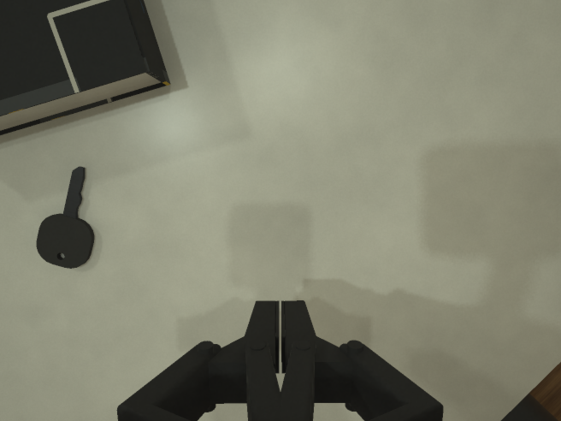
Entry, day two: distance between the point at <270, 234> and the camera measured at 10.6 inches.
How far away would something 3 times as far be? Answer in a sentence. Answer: Going by the figure you gave, it's 31.8 inches.
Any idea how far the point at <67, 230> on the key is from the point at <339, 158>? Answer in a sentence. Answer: I get 8.1 inches.
